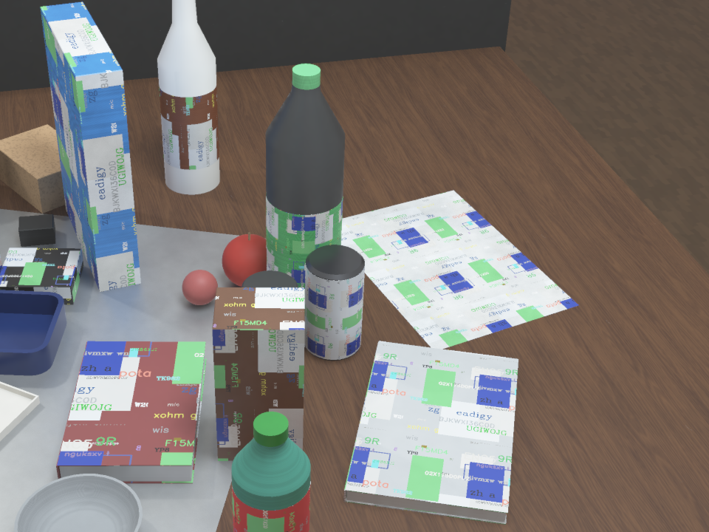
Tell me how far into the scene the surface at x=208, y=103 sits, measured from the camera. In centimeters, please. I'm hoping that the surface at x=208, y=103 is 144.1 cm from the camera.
153.5
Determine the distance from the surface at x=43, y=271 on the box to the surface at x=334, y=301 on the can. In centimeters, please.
37.6
